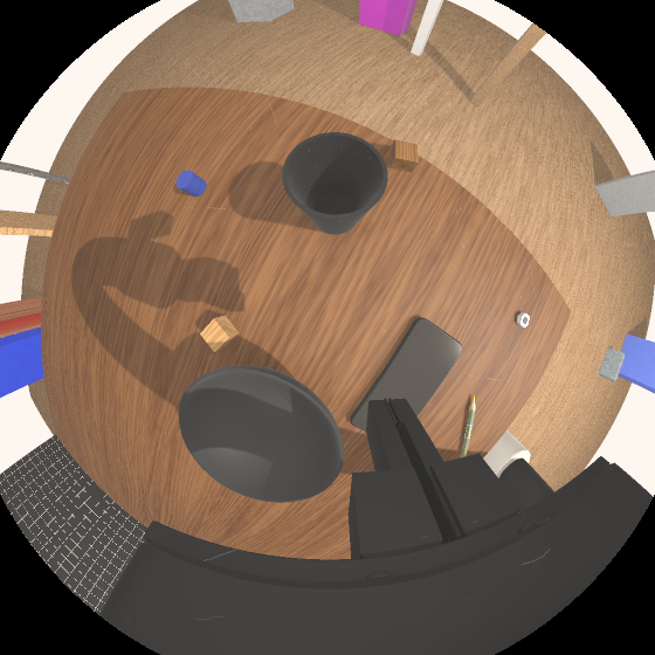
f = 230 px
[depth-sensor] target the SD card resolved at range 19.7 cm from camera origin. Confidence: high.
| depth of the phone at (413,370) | 22.7 cm |
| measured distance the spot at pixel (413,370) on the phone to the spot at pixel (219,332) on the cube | 20.2 cm |
